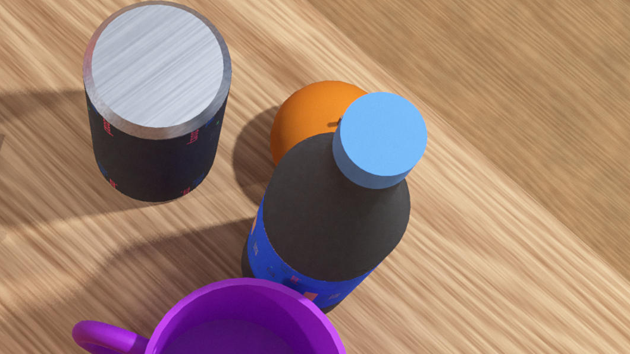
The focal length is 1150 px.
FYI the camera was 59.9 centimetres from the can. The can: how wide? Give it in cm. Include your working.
Depth = 59.9 cm, as given
Endpoints: (88, 111), (228, 91)
Span in pixels = sqrt((228 - 88)^2 + (111 - 91)^2) = 141 px
Actual span = depth * span in pixels / focal length = 59.9 * 141 / 1150 = 7.3 cm
